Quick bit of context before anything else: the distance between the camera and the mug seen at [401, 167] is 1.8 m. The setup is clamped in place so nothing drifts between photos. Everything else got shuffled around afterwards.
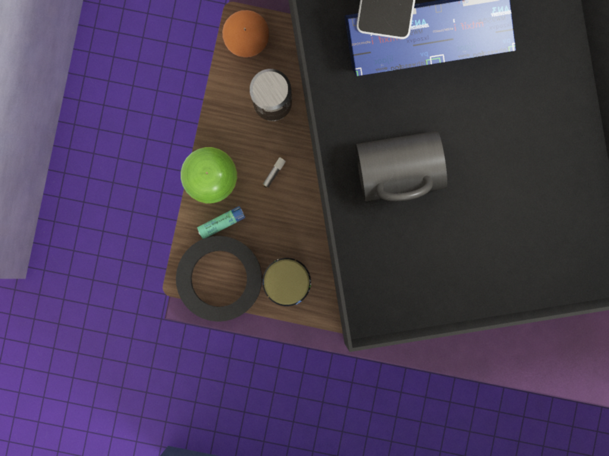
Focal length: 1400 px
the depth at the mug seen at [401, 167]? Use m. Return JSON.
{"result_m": 1.8}

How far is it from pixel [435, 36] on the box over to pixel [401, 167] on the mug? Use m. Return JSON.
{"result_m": 0.18}

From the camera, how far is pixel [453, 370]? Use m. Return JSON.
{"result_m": 1.87}

